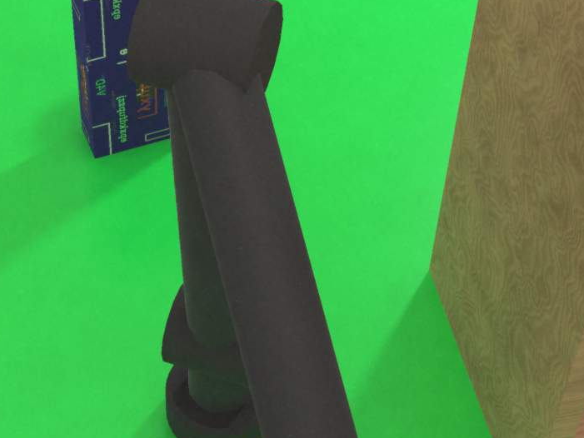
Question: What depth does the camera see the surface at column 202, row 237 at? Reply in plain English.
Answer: Somewhere near 93.6 cm.

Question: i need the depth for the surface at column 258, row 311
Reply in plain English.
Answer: The depth is 77.2 cm.

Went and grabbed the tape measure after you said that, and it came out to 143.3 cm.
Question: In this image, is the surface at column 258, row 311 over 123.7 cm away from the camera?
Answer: yes

